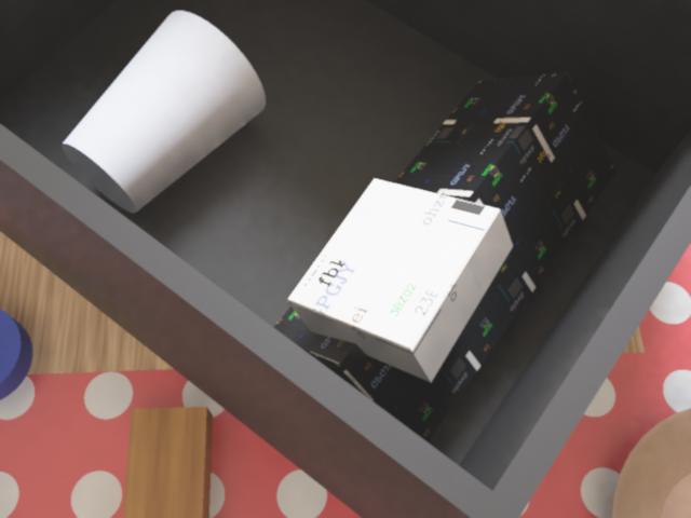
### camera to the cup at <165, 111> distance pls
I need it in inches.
16.7

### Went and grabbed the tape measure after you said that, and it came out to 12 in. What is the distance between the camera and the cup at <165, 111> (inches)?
12

